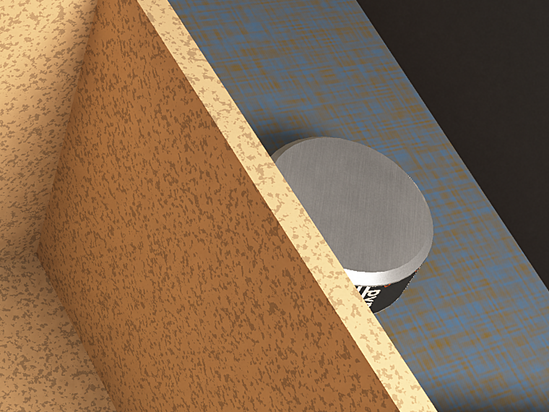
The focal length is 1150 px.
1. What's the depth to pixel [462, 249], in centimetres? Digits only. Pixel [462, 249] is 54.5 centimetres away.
54.5
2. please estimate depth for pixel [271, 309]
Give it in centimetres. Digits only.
32
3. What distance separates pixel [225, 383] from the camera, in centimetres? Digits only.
35.5
